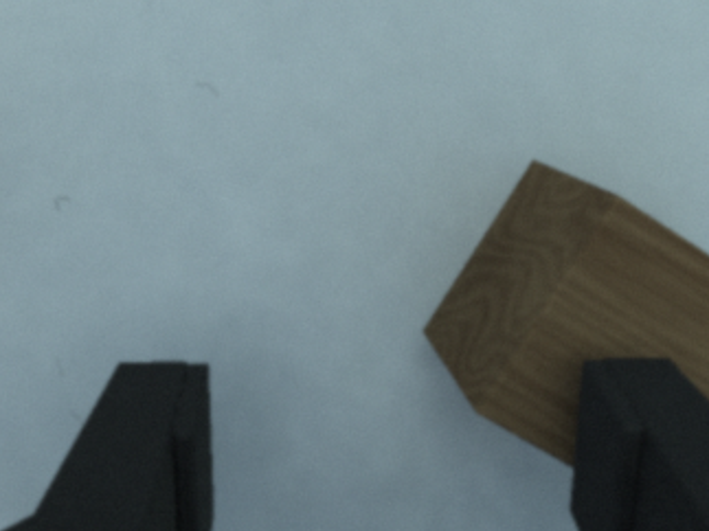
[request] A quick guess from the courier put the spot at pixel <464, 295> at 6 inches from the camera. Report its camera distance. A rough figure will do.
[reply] 5 inches
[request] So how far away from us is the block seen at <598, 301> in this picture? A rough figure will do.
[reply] 4 inches
